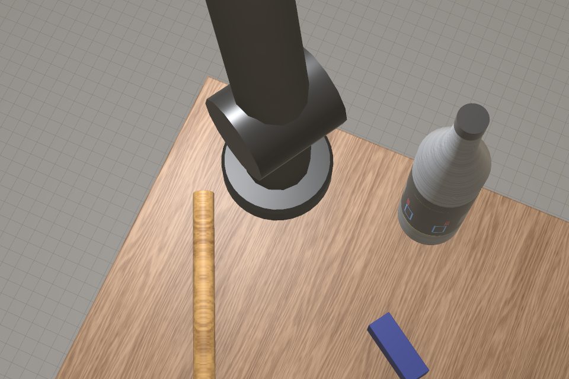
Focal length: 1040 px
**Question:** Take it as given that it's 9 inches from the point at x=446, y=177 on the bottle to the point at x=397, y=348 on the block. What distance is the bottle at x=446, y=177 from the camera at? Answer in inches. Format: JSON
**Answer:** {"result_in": 40.2}

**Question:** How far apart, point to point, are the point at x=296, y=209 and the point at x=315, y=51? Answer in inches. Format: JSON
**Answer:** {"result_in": 35.4}

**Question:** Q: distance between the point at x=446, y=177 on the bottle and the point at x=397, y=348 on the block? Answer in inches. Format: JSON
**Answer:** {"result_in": 9}

